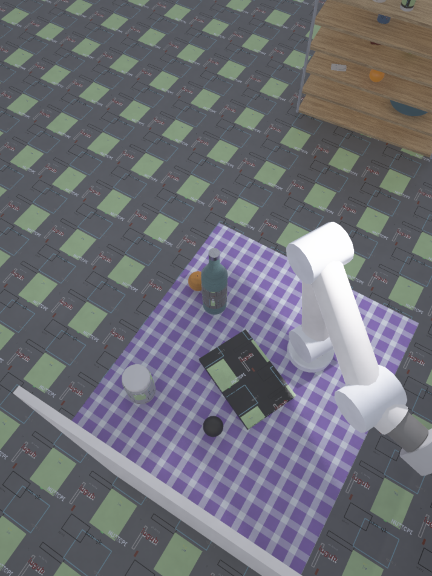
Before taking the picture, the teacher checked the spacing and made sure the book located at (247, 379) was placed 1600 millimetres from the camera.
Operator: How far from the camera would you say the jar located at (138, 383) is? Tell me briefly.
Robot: That's 1468 millimetres.
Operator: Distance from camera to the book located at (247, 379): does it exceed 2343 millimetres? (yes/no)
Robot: no
